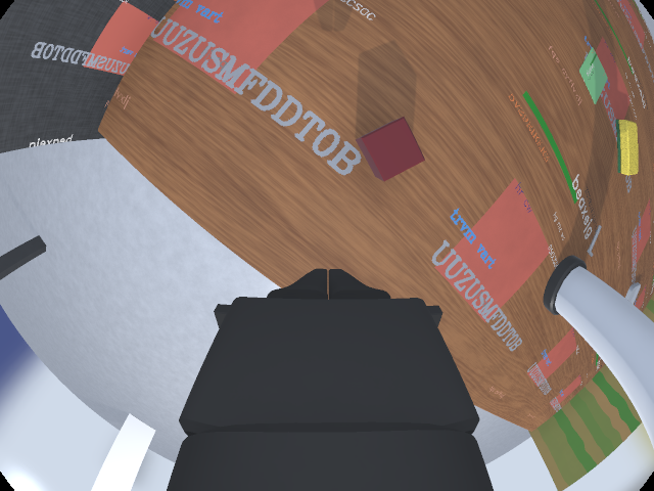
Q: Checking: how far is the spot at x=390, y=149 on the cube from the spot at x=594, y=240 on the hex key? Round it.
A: Straight line: 37 cm.
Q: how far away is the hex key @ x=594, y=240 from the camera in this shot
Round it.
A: Somewhere near 21 cm.
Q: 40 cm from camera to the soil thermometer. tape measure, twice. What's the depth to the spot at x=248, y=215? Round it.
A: Roughly 21 cm from the viewpoint.
